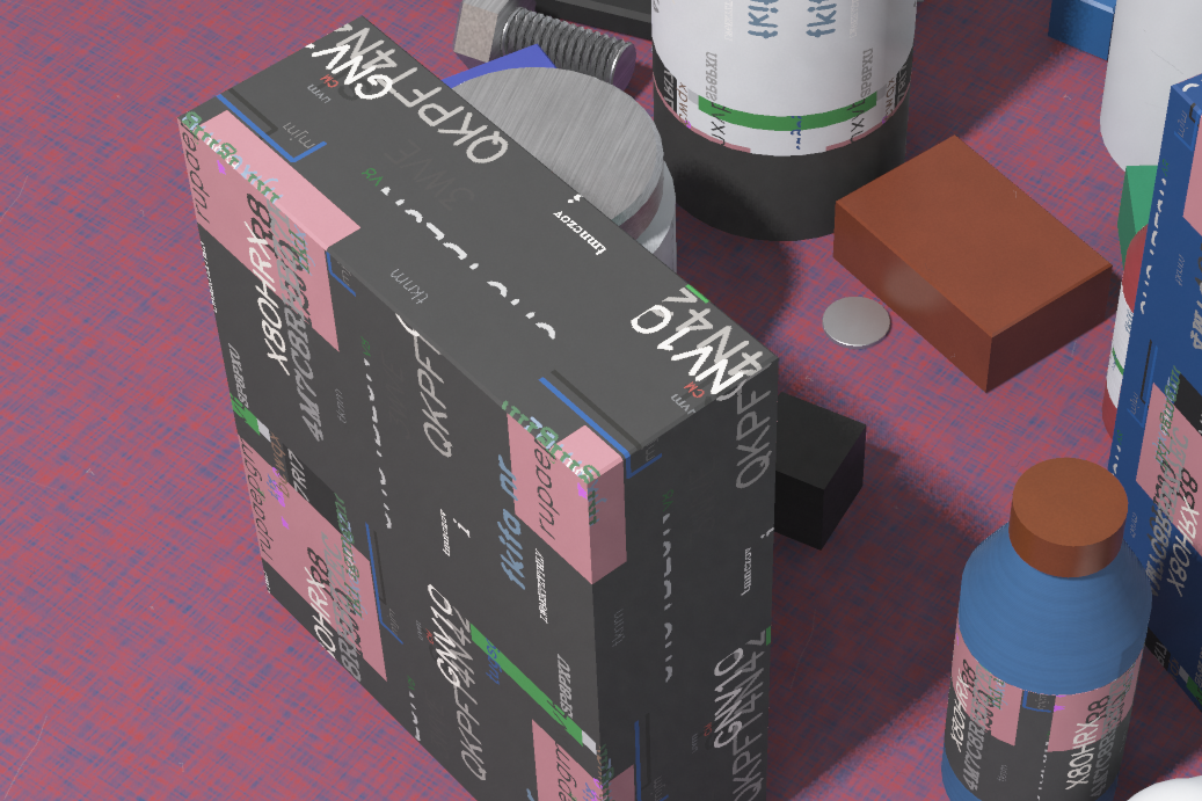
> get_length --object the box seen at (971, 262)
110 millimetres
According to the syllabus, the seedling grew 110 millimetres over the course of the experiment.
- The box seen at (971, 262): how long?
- 110 millimetres
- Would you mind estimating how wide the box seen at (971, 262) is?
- 76 millimetres
